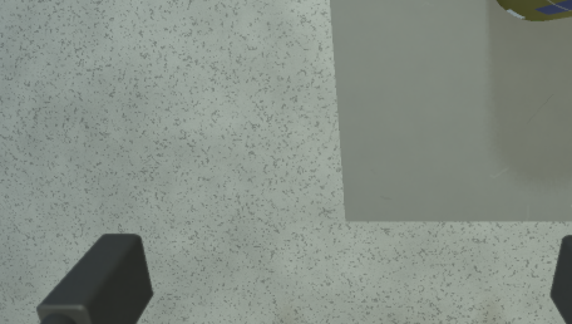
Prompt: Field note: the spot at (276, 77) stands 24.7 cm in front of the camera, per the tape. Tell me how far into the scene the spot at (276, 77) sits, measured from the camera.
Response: 24.7 cm

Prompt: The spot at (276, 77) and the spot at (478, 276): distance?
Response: about 16.9 cm

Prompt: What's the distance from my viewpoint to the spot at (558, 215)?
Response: about 22 cm

